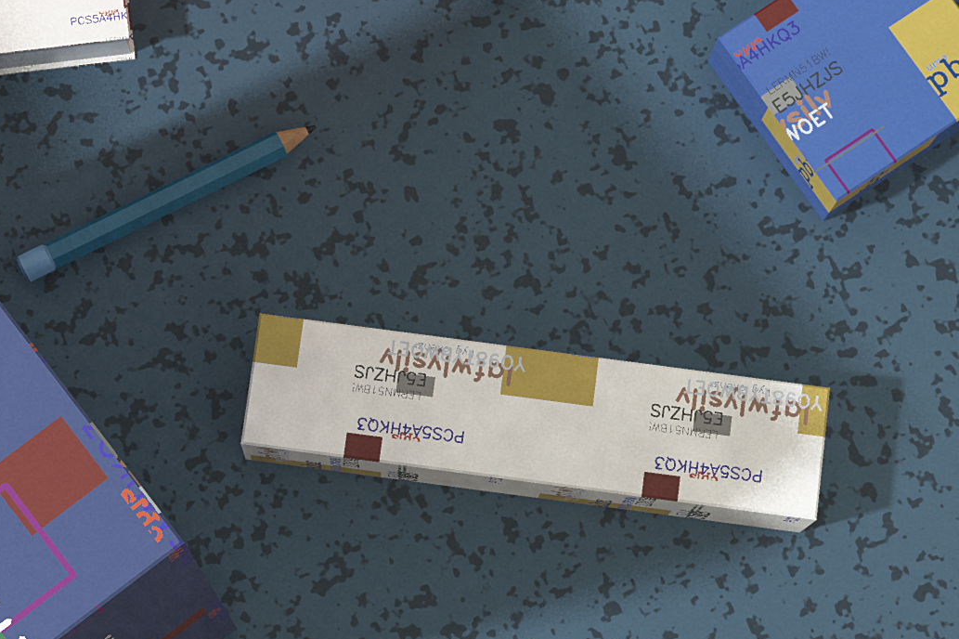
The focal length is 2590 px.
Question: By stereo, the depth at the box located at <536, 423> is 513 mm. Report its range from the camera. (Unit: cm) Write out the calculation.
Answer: Distance: about 51.3 cm (given)
No estimate is needed, so the answer is 51.3 cm.
